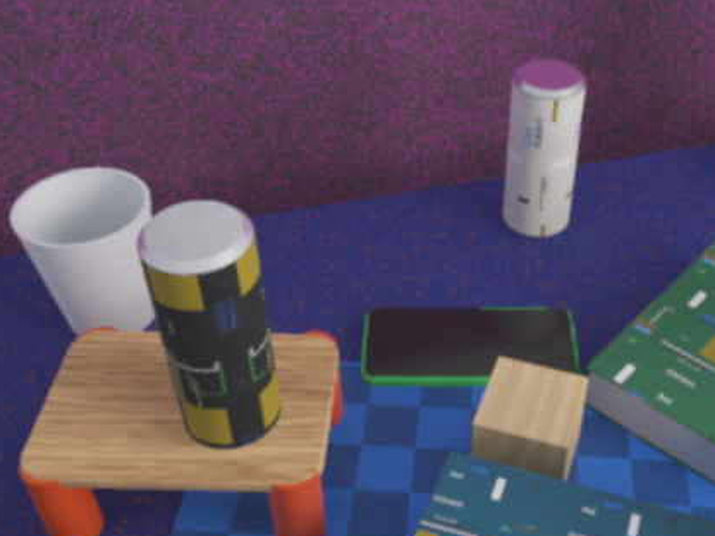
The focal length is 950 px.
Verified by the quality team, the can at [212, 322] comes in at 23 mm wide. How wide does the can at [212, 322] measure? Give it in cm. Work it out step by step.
True span = 2.3 cm (your figure)
So the width is 2.3 cm.
